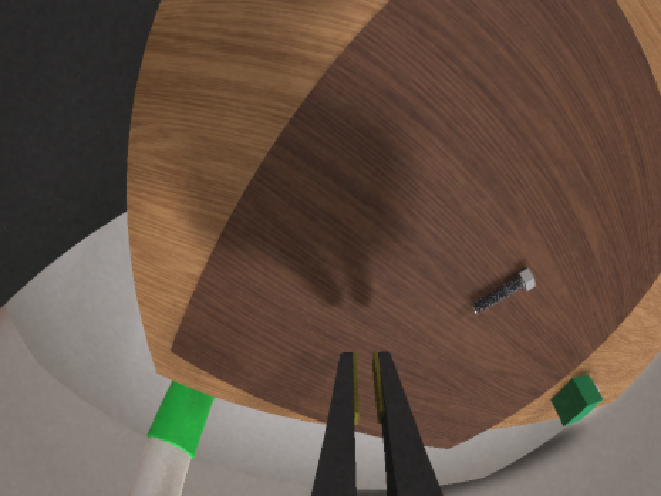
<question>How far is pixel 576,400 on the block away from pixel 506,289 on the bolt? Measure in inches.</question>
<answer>10.3 in.</answer>
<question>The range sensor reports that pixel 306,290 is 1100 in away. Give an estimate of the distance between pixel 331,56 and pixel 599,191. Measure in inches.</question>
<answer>7 in.</answer>
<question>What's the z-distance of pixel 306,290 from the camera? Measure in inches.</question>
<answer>I think there's been a mix-up: it looks like 5.7 in, not 1100 in.</answer>
